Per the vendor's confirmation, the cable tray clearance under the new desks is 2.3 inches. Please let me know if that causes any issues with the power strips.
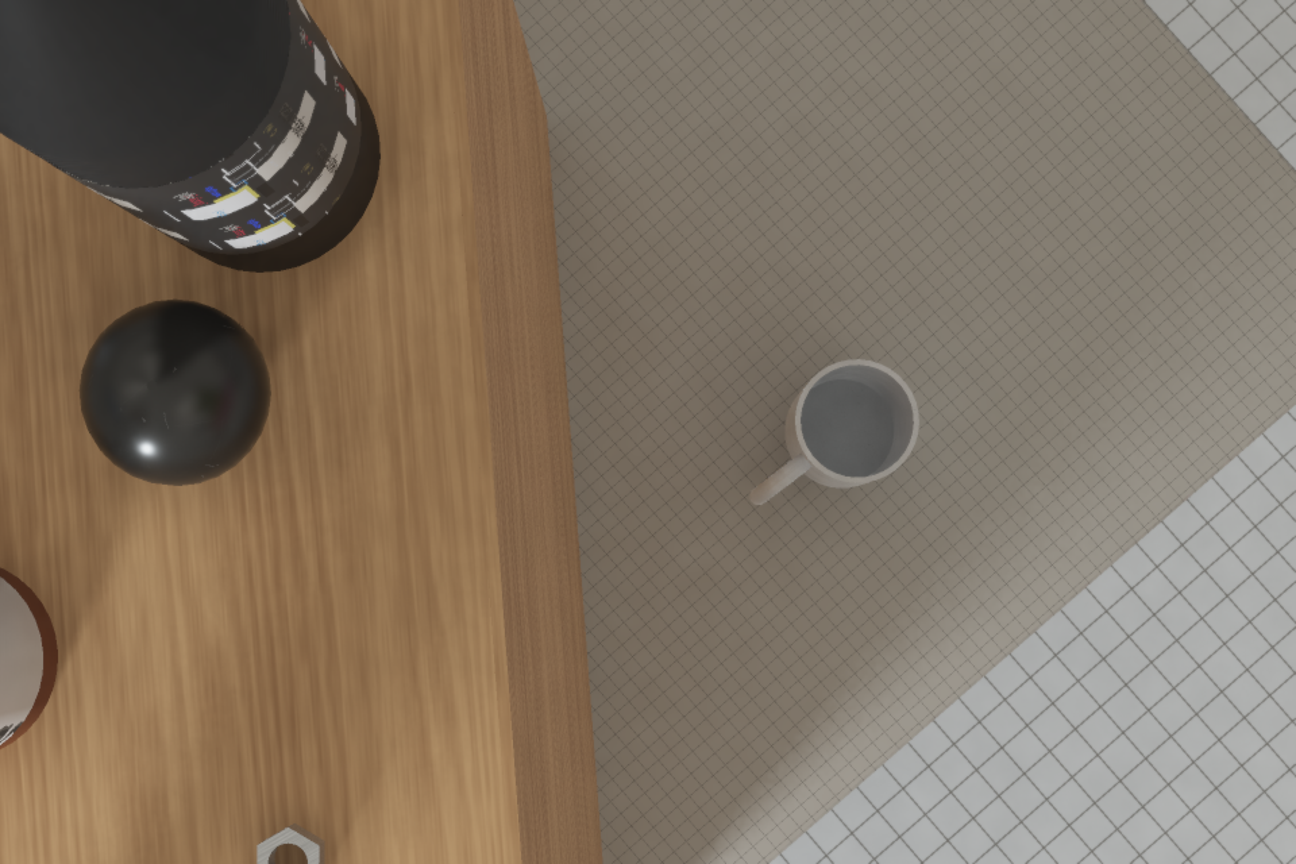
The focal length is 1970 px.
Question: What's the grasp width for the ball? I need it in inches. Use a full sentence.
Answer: The ball has a width of 2.2 inches.

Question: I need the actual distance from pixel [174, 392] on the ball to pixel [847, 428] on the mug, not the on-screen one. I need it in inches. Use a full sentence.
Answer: Between pixel [174, 392] on the ball and pixel [847, 428] on the mug, the distance is 25.6 inches.

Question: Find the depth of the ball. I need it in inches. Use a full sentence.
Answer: The ball sits 22.5 inches from the camera.

